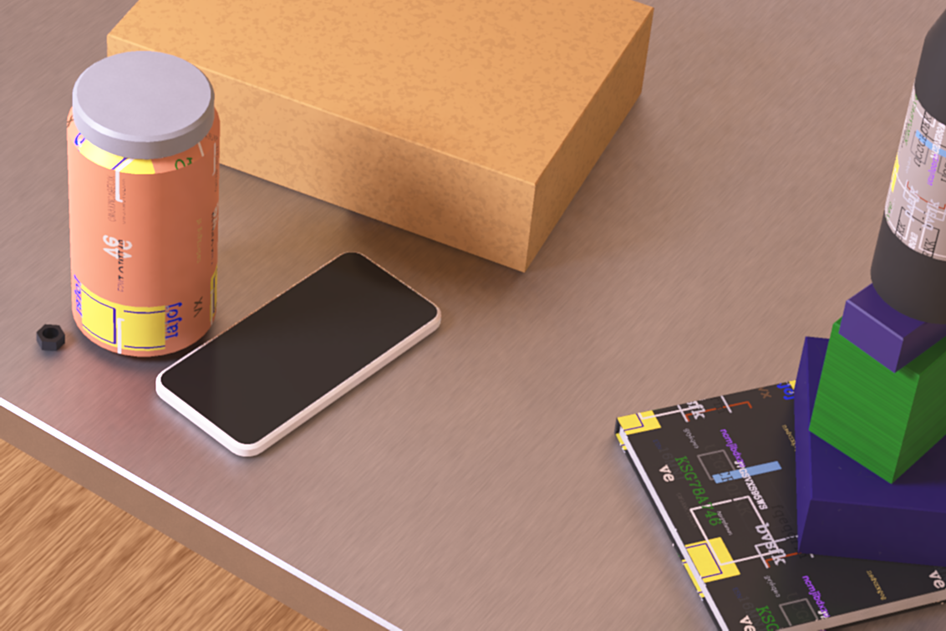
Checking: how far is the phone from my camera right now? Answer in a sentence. It's roughly 1.48 m from the lens.
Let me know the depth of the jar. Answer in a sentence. I'd say 1.4 m.
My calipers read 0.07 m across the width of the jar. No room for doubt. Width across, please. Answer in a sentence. The answer is 0.07 m.
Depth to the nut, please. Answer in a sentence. The camera is 1.41 m from the nut.
